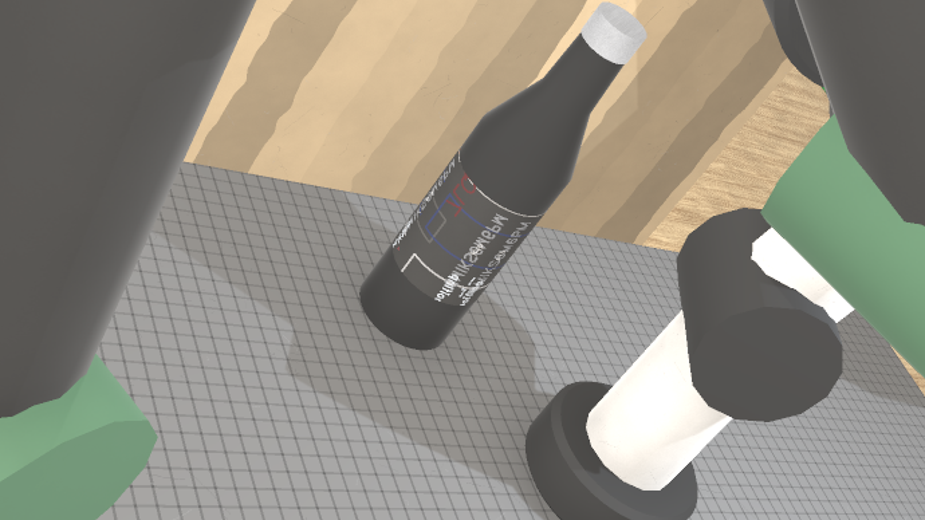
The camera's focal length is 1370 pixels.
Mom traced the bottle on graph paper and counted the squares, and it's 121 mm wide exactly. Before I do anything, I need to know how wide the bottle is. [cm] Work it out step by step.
Actual size = 12.1 cm, as given
So the width is 12.1 cm.
